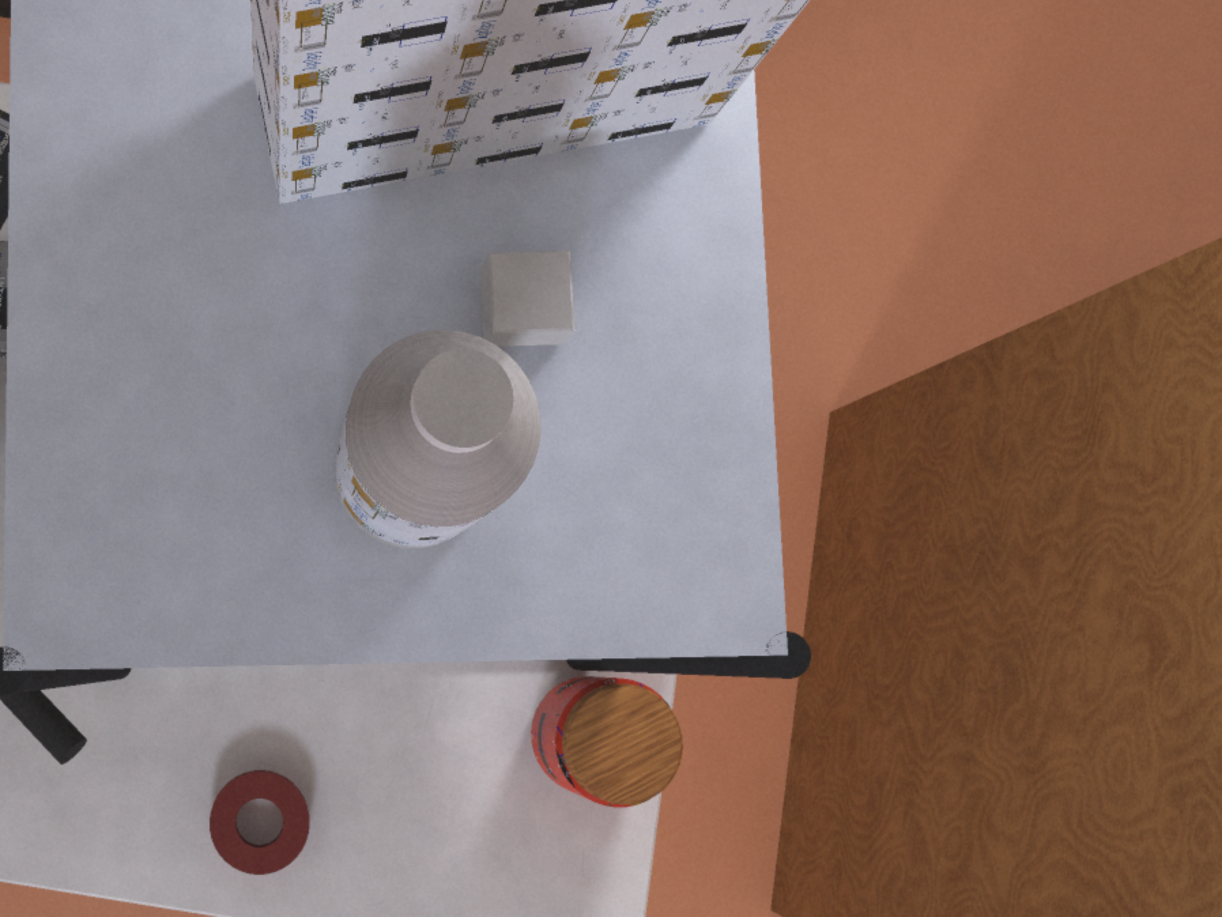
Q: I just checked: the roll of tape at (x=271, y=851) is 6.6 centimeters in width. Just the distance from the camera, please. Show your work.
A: Physical span ≈ 6.6 cm (from the question)
Endpoints: (210, 822), (309, 822)
Apparent span = 309 − 210 = 99 px
Focal length ≈ 1740 px
Depth = focal length × physical span / apparent span = 1740 × 6.6 / 99 = 116.0 cm
